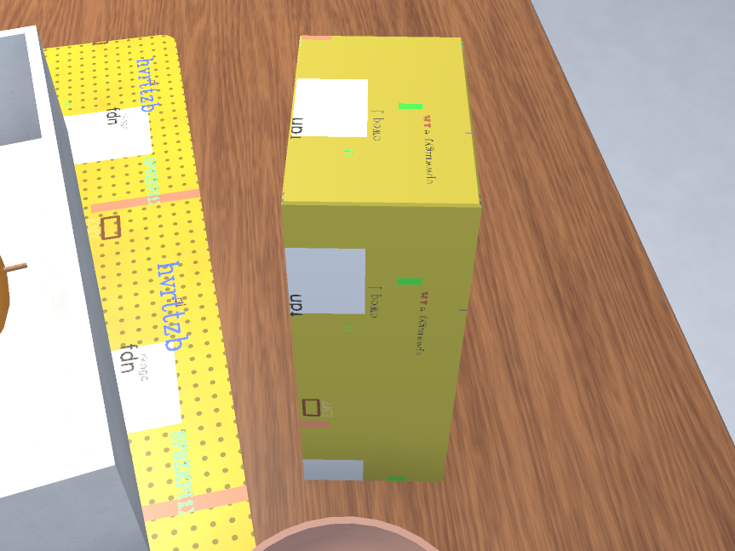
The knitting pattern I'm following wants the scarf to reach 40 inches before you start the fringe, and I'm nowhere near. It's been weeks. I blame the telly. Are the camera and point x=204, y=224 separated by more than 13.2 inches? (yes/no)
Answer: Yes.
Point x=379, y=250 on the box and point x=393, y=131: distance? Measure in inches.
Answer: 1.6 inches.
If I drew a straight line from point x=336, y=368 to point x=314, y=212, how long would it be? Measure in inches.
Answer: 3.1 inches.
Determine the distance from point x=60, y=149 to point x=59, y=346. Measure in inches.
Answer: 3.9 inches.
